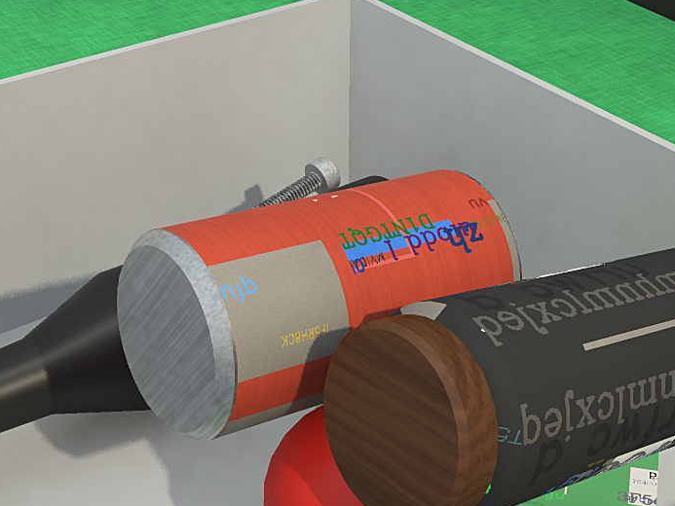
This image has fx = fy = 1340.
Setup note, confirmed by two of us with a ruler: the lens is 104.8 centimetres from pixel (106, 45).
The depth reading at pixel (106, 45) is 104.8 centimetres.
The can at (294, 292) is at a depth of 46.5 centimetres.
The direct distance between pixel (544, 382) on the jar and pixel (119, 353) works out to 25 centimetres.
